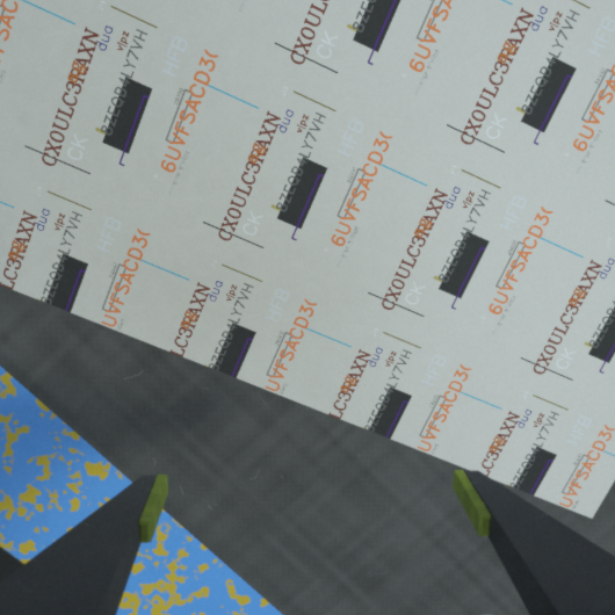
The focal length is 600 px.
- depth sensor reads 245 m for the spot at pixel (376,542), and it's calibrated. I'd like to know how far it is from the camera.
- About 245 mm, going by the photo. Is 245 m a typo?
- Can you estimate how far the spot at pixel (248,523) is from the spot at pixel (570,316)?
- 148 mm
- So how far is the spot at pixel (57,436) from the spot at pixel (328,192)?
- 138 mm
